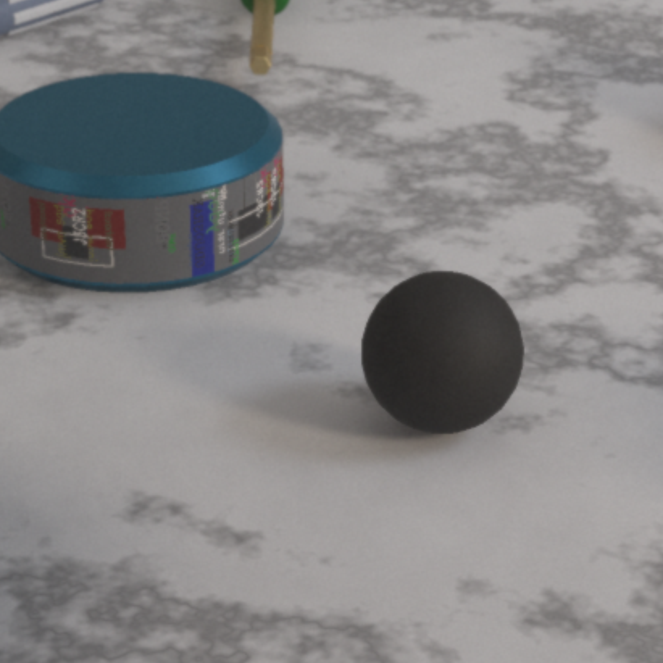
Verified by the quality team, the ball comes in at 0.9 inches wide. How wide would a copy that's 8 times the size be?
7.2 inches
